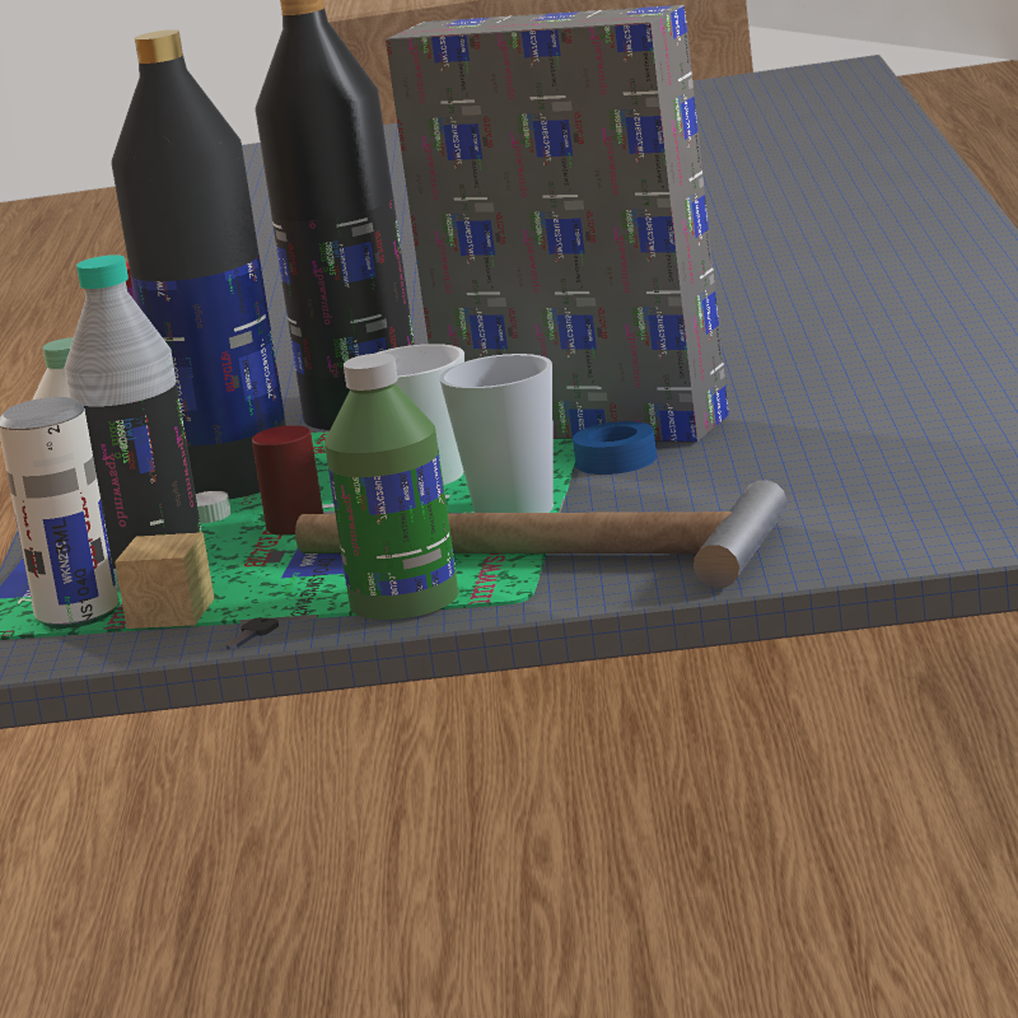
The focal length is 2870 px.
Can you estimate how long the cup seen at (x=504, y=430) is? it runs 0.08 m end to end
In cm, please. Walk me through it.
Real size ≈ 8.0 cm, as given
Answer: 8.0 cm
